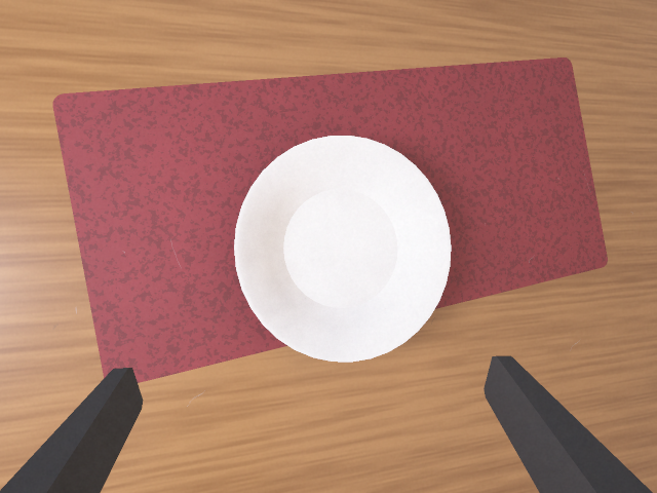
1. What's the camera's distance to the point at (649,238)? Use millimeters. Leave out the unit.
354
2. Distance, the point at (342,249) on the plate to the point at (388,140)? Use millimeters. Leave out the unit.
100
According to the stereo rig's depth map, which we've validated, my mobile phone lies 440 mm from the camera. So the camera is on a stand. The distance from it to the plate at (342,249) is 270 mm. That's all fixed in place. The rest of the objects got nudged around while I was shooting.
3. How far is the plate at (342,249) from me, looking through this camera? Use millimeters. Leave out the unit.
270
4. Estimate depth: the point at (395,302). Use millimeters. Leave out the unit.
273
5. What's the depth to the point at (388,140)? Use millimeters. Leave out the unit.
289
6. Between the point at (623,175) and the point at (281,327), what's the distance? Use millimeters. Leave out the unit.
370
